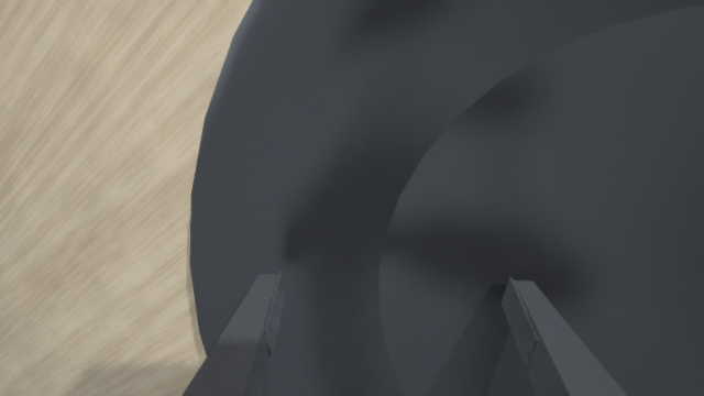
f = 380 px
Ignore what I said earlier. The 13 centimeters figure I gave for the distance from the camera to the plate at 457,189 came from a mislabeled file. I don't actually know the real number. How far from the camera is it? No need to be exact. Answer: About 11 centimeters
